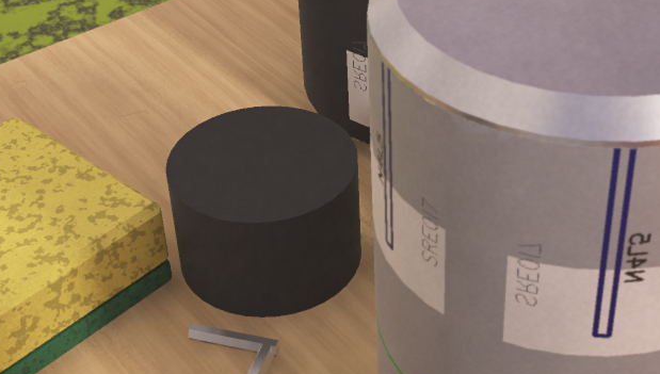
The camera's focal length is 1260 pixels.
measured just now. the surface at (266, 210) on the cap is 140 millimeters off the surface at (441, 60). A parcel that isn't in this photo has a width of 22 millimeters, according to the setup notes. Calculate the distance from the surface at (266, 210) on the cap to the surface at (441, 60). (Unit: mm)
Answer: 140
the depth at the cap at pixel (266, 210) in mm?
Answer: 318
